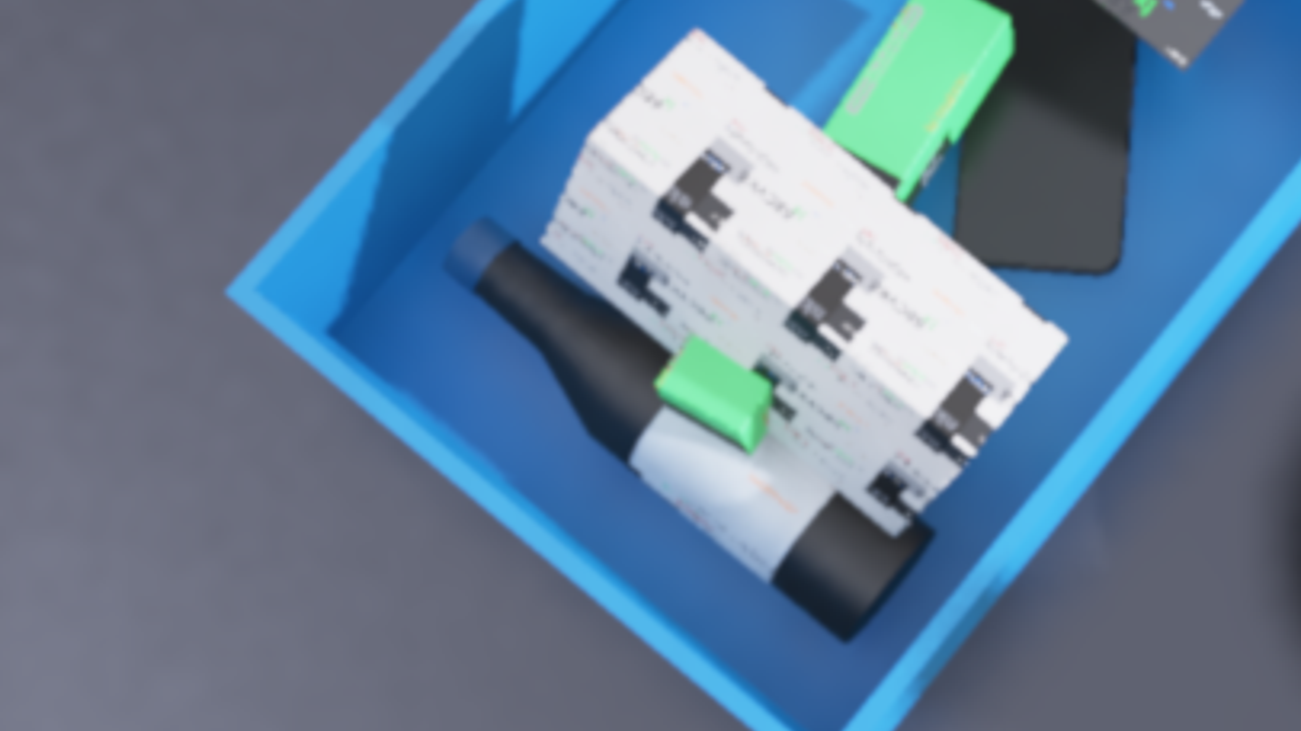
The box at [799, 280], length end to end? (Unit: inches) 7.2
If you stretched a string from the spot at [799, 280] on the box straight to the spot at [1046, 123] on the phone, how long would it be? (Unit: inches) 7.7
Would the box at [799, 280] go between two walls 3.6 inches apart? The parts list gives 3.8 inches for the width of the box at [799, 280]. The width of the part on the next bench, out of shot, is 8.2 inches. nope
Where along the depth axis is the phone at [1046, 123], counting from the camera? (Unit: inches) 47.2
